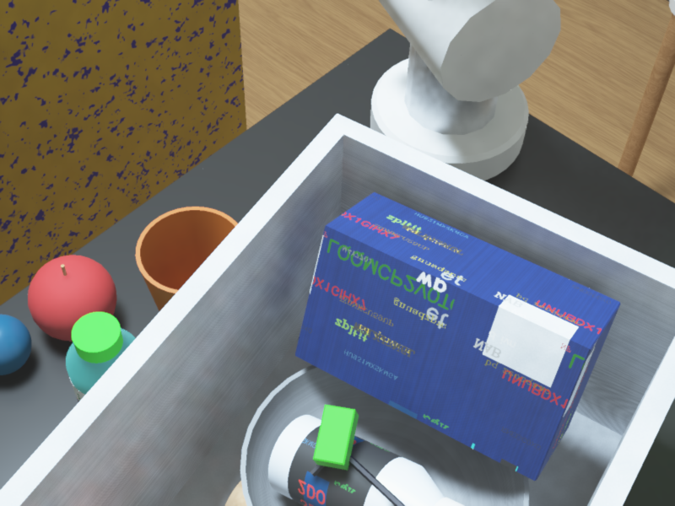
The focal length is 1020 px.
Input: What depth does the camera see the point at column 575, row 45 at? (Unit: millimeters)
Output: approximately 2053 millimetres
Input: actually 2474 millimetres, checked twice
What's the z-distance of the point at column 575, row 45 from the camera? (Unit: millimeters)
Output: 2474 millimetres
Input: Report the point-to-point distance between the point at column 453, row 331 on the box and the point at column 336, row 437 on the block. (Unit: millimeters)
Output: approximately 108 millimetres
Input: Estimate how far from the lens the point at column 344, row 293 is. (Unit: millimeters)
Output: approximately 735 millimetres
